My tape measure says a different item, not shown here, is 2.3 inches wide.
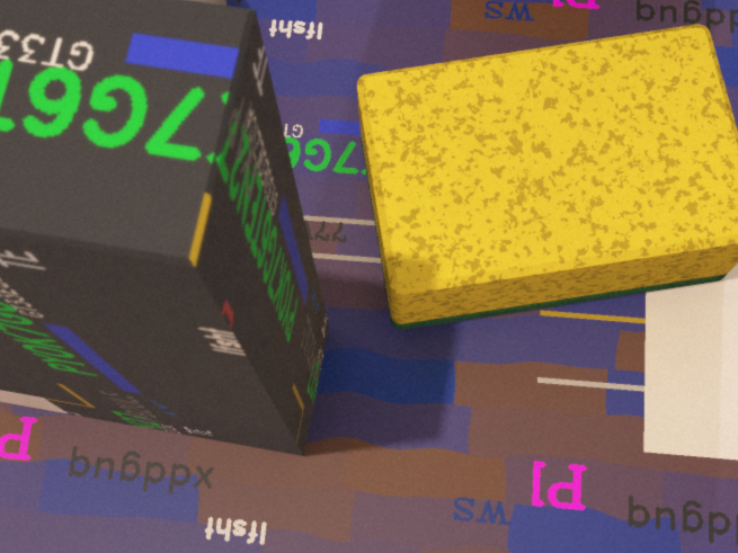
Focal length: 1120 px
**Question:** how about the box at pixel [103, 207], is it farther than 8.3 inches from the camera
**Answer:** no

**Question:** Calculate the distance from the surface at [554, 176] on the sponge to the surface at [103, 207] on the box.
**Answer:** As the crow flies, the surface at [554, 176] on the sponge to the surface at [103, 207] on the box is 6.8 inches.

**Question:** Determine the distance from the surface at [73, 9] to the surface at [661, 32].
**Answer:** The 3D distance between the surface at [73, 9] and the surface at [661, 32] comes to 7.8 inches.

